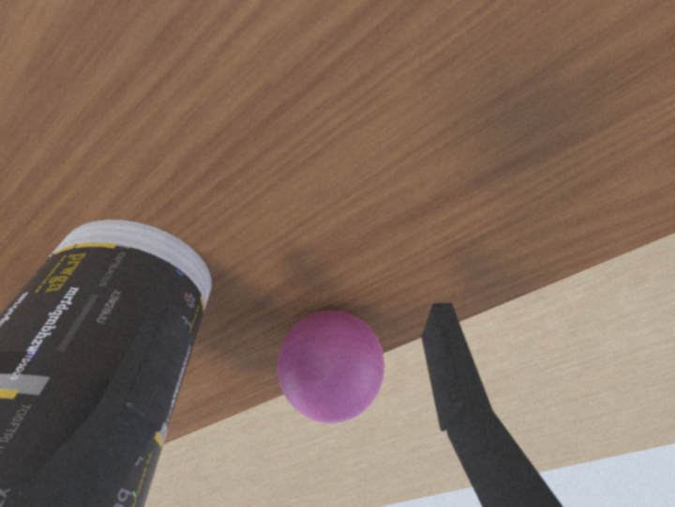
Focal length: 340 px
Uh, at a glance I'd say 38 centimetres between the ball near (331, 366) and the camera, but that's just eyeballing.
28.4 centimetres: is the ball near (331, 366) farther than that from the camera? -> nope
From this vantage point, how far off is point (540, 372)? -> 195.6 centimetres
